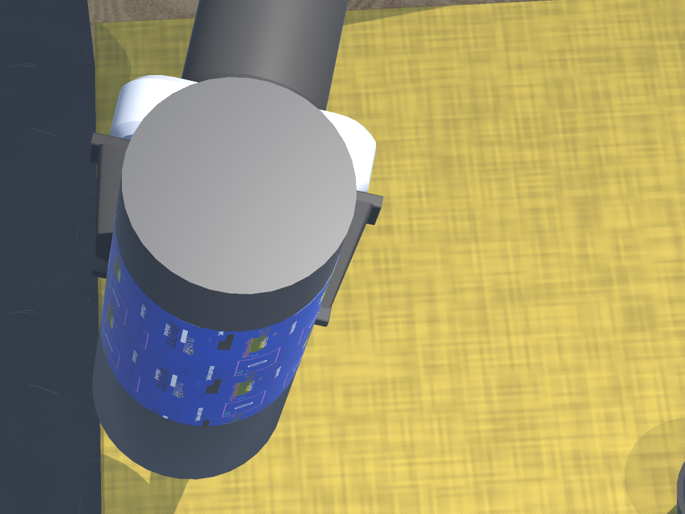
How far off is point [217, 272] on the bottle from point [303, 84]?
About 0.198 m apart.
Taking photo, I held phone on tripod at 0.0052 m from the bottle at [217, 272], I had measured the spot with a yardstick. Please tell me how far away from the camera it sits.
0.0052 m can't be right. It looks like about 0.924 m.
